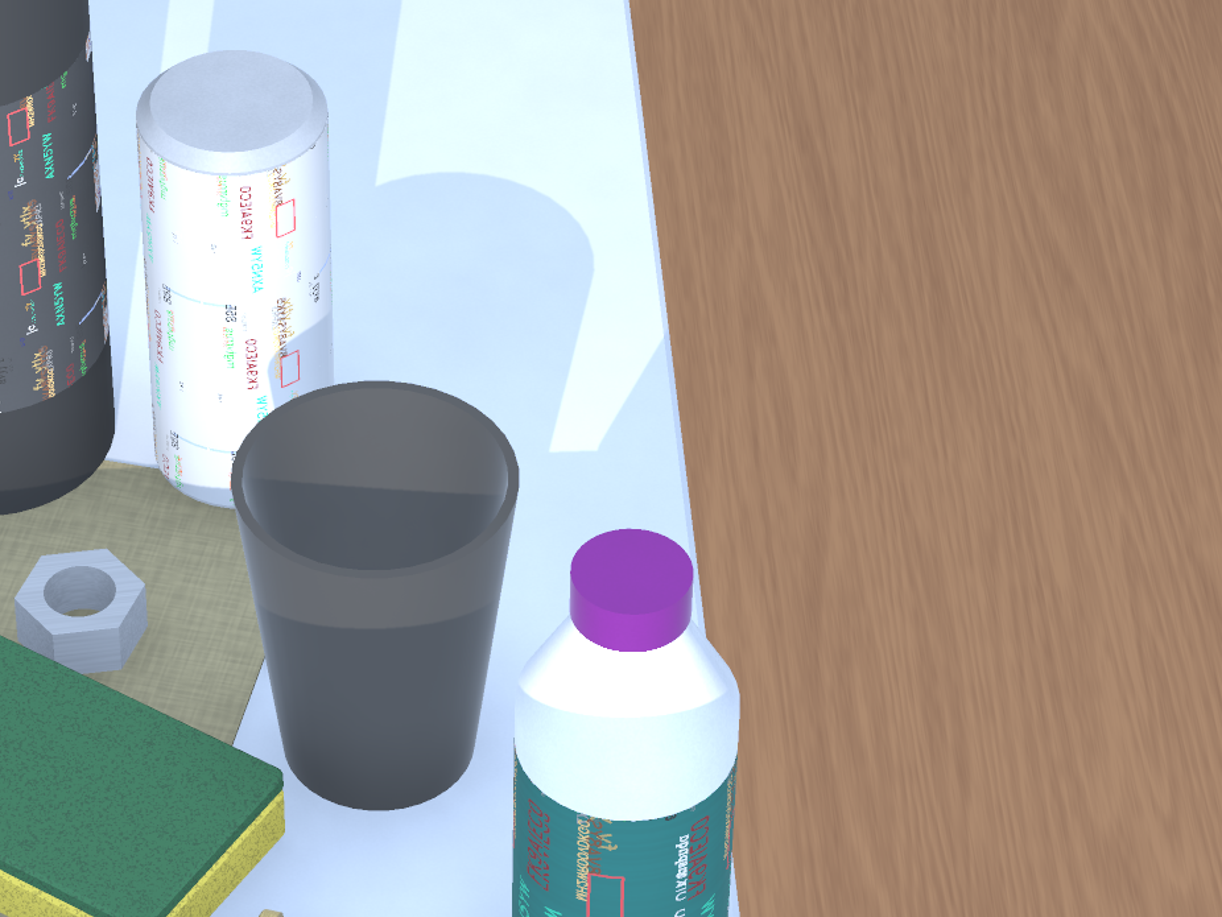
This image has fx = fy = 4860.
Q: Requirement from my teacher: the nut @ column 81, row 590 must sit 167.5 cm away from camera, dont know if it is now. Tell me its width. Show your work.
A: Depth ≈ 136.1 cm
Edge pixels: (15, 618), (146, 606)
Span in pixels = √((146 − 15)² + (618 − 606)²) = 132 px
Physical span = depth × span in pixels / focal length = 136.1 × 132 / 4860 = 3.7 cm
